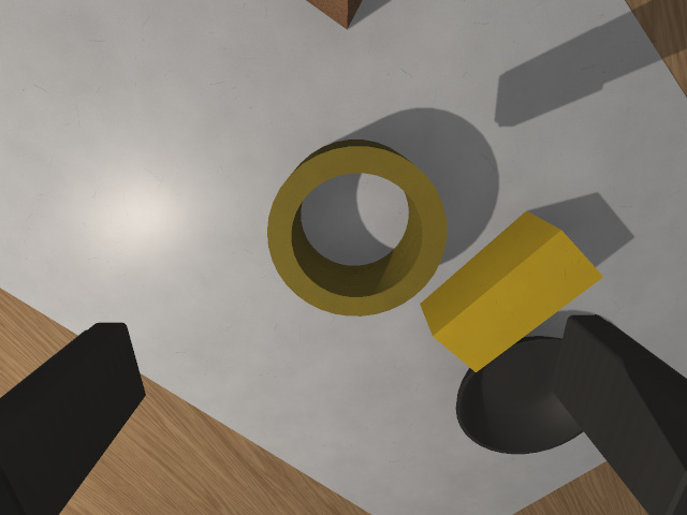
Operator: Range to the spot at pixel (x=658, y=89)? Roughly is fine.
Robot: 21 cm.
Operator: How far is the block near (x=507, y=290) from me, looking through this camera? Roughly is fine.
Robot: Somewhere near 22 cm.
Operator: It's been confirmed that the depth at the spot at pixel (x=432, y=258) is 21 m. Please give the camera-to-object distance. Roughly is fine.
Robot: Roughly 21 cm. The 21 m figure must have the wrong number or unit.
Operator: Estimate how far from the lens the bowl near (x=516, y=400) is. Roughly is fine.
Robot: Roughly 31 cm from the viewpoint.
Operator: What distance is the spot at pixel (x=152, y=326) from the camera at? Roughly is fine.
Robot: I'd estimate 28 cm.
